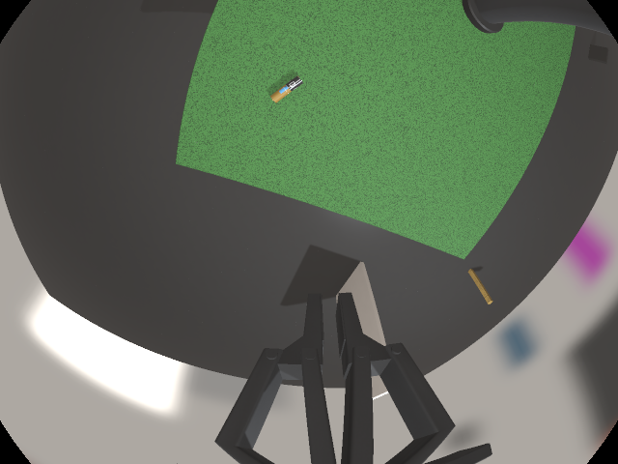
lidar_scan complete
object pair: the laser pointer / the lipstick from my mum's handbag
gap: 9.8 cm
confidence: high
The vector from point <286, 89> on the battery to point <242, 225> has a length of 135.6 cm.
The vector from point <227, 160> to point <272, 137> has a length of 8.7 cm.
